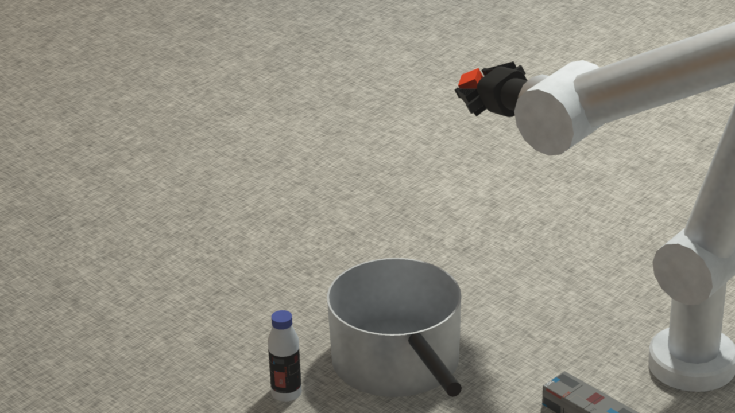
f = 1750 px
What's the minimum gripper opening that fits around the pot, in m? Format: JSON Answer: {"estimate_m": 0.19}
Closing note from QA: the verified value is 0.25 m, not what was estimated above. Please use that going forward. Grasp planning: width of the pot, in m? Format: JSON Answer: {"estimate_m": 0.25}
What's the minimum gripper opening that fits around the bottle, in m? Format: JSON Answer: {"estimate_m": 0.06}
